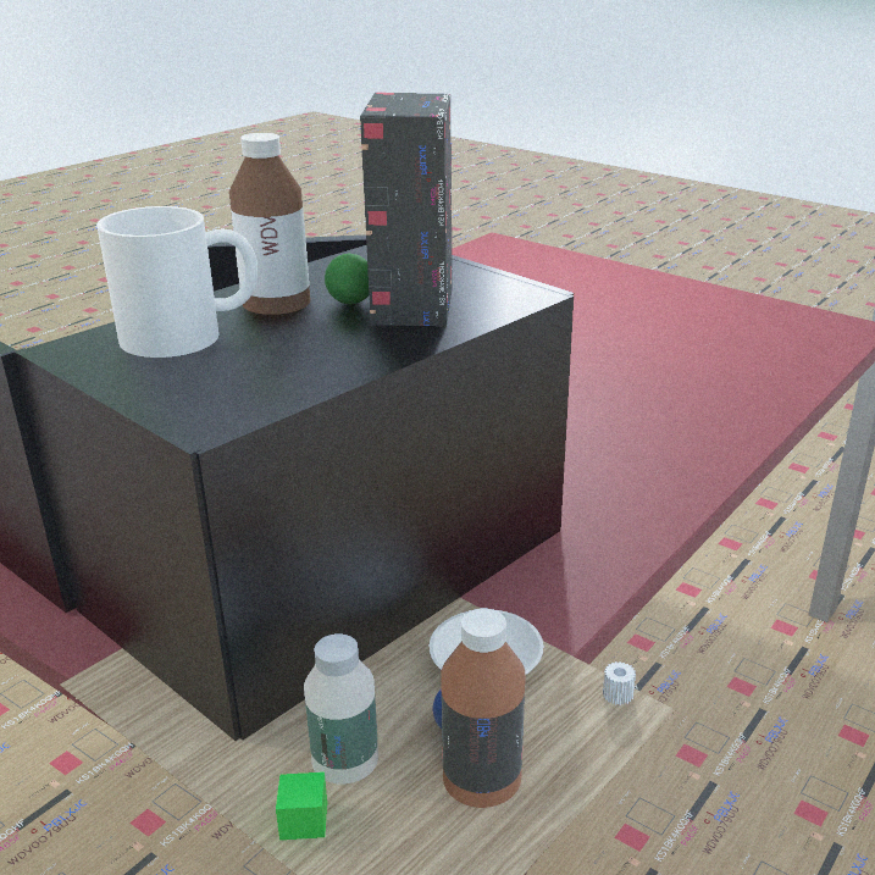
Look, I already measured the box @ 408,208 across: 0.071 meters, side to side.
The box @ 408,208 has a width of 0.071 meters.
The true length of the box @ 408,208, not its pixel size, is 0.194 meters.
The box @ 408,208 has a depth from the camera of 0.845 meters.
